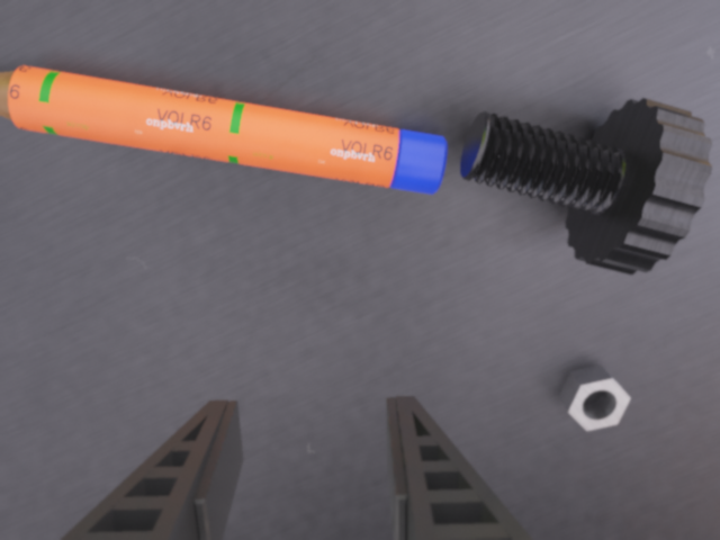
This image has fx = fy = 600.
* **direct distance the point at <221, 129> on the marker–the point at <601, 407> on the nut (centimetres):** 16.4
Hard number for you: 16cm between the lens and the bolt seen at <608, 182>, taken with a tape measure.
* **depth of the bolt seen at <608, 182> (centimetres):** 16
